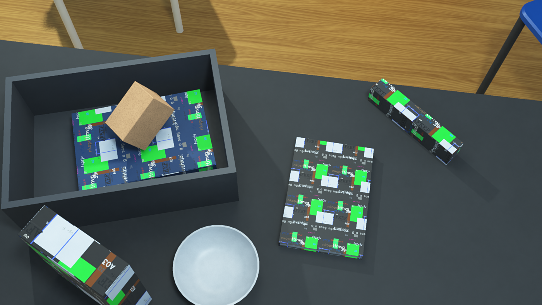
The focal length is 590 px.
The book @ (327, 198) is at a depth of 107.2 centimetres.
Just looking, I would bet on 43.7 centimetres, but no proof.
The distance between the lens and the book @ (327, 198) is 107.2 centimetres.
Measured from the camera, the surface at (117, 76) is 110.1 centimetres away.
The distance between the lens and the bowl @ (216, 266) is 102.2 centimetres.
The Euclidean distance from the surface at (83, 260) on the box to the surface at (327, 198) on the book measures 44.5 centimetres.
